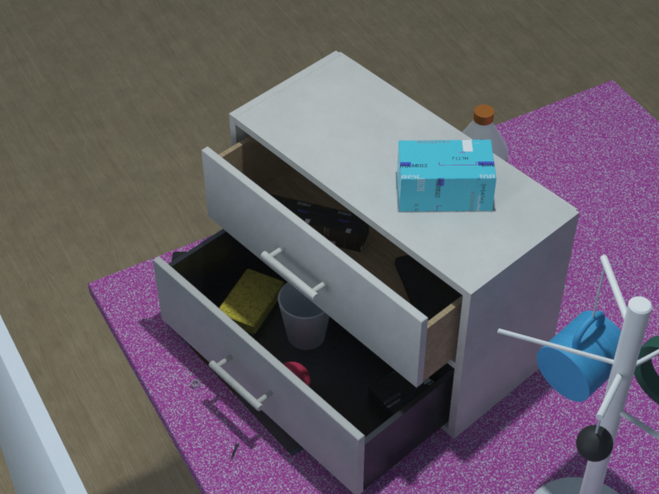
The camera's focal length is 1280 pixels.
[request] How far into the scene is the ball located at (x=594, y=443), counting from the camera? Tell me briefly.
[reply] About 149 centimeters from the camera.
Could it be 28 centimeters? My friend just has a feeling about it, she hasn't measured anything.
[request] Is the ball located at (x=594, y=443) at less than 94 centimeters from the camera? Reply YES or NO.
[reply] NO
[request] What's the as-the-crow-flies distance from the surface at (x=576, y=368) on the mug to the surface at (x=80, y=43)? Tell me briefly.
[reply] 274 centimeters or so.
